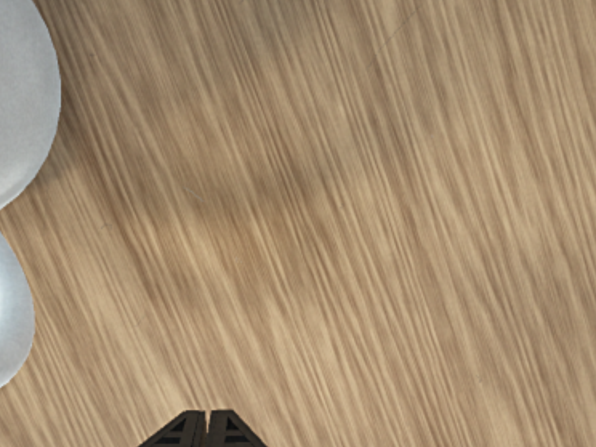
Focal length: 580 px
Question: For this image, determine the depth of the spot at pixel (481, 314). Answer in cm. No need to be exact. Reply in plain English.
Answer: It's roughly 18 centimeters from the lens.

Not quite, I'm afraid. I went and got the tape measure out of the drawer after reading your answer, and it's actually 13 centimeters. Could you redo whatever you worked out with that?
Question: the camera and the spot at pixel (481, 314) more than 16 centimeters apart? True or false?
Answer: false

